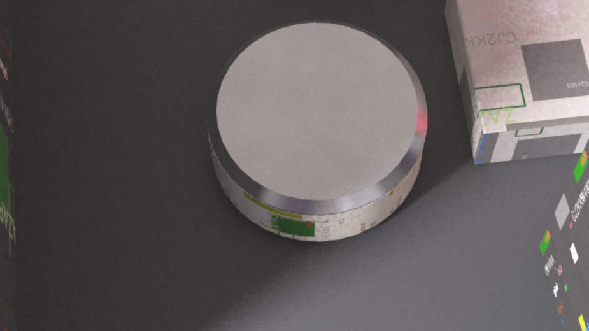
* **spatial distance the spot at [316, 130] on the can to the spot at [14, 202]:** 126 millimetres
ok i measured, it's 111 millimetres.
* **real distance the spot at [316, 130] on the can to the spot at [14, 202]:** 111 millimetres
